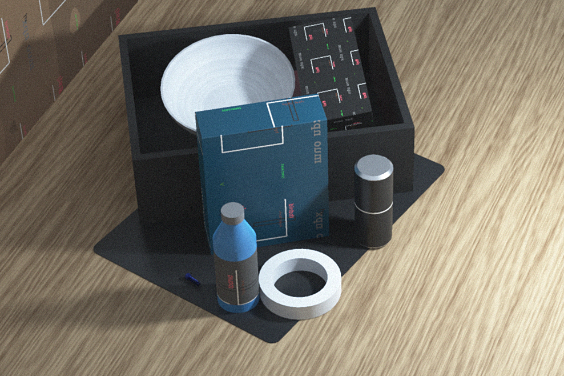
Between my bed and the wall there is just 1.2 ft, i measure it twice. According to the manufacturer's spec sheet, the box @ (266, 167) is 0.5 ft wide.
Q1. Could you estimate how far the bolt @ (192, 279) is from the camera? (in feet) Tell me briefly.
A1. 6.4 ft from the camera.

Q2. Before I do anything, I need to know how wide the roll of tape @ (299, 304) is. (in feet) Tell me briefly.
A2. 0.3 ft wide.

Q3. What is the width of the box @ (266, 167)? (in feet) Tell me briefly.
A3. 0.5 ft

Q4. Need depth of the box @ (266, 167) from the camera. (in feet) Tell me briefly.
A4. 6.3 ft from the camera.

